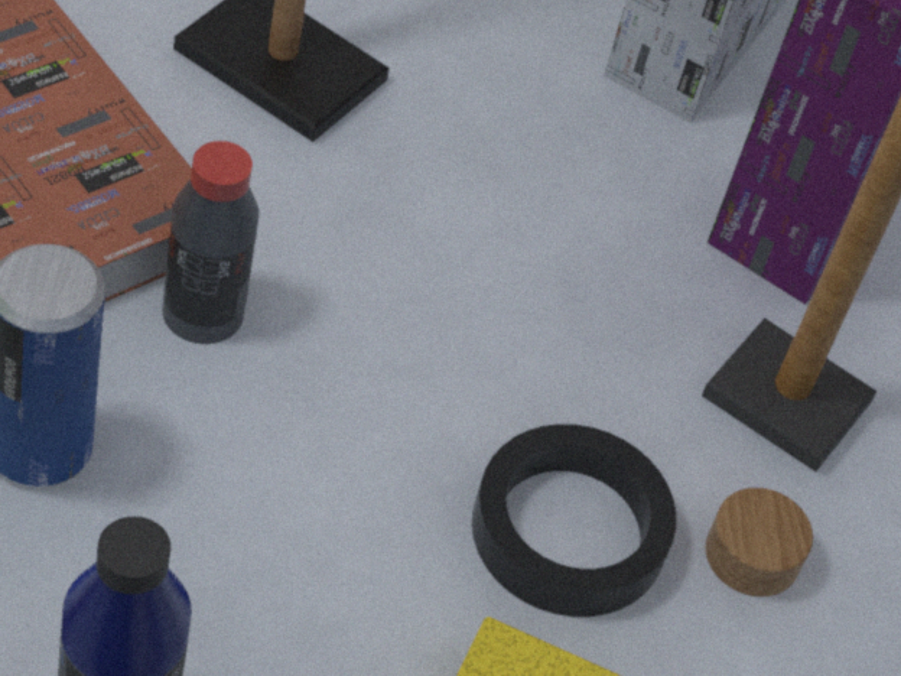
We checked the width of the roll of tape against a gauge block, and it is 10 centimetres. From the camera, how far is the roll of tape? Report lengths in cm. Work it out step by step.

True size = 10.0 cm (as stated)
Opposite edges: (478, 488), (667, 551)
Size in pixels = √((667 - 478)² + (551 - 488)²) = 199 px
Focal length ≈ 2280 px
Depth = focal length × true size / size in pixels = 2280 × 10.0 / 199 = 114.6 cm
